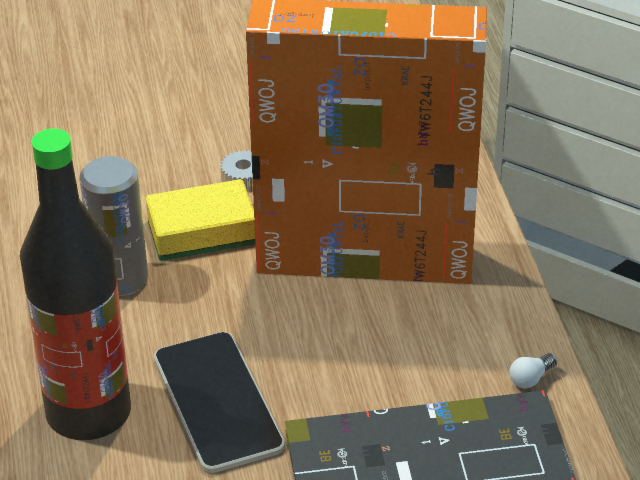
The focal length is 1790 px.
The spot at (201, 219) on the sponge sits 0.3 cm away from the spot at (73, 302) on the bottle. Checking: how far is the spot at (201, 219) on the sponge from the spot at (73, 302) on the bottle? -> Roughly 0.3m. The 0.3 cm figure must have the wrong number or unit.
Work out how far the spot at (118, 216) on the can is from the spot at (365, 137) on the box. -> They're about 0.24m apart.
